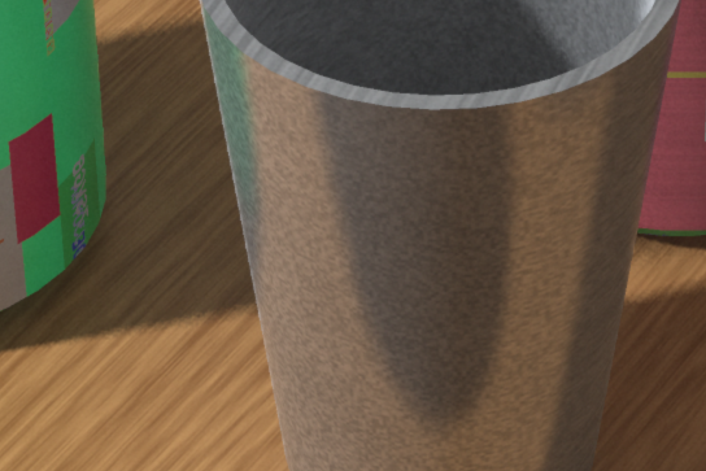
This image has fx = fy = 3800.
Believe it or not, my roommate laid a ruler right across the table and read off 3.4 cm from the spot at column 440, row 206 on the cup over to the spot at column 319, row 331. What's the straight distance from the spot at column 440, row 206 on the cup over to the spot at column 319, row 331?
3.4 cm

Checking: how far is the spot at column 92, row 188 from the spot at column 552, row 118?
12 cm

